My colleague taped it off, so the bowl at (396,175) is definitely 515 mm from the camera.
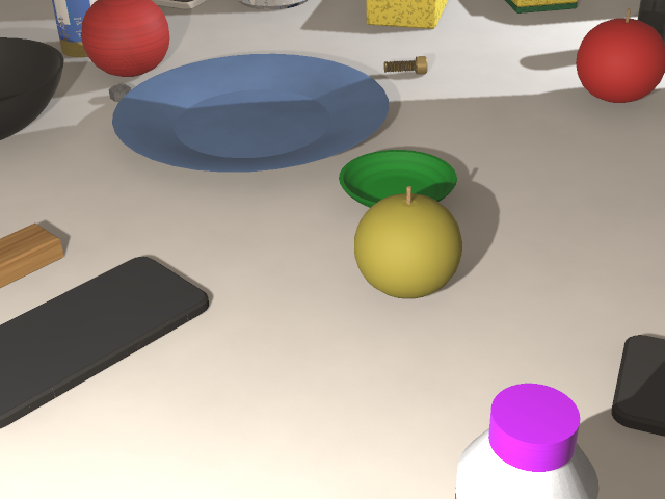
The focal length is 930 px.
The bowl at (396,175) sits 515 mm from the camera.
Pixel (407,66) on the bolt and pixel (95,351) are 331 mm apart.
